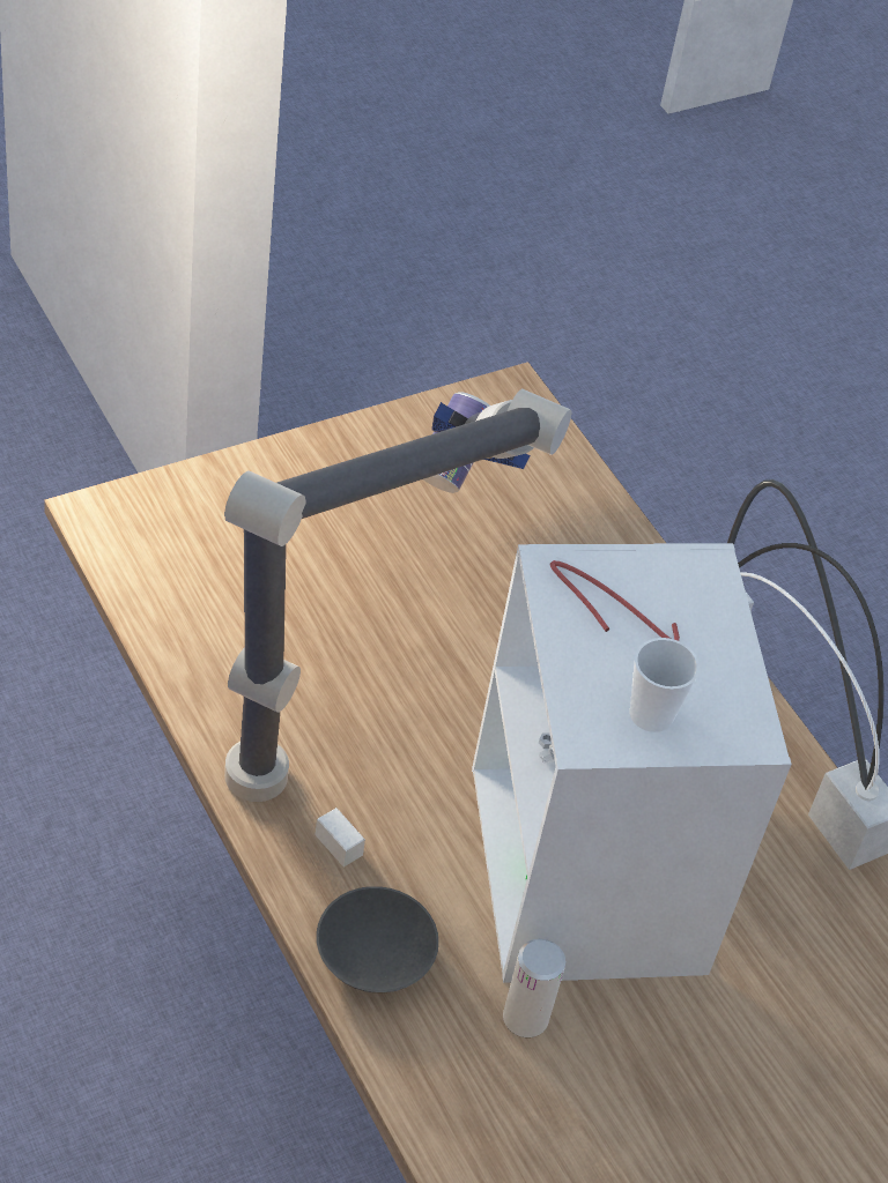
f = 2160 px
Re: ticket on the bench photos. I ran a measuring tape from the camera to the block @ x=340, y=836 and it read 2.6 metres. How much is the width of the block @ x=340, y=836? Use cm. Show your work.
Distance from the camera: about 260.0 cm (given)
Edge pixels: (327, 848), (352, 826)
Size in pixels = sqrt((352 - 327)^2 + (848 - 826)^2) = 33 px
True size = distance from the camera * size in pixels / focal length = 260.0 * 33 / 2160 = 4.0 cm
